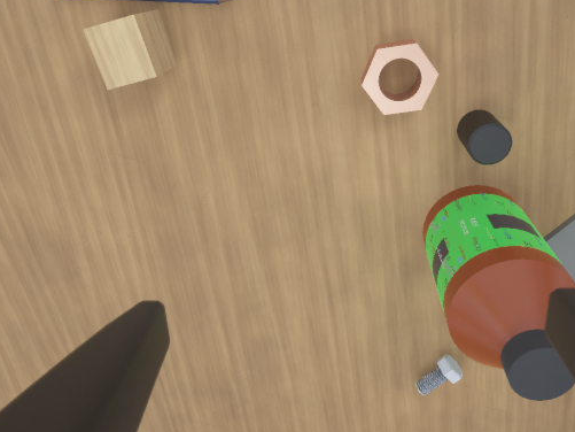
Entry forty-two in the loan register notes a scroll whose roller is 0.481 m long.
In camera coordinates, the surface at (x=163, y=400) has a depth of 0.456 m.
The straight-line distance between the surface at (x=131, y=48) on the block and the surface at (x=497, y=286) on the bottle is 0.23 m.
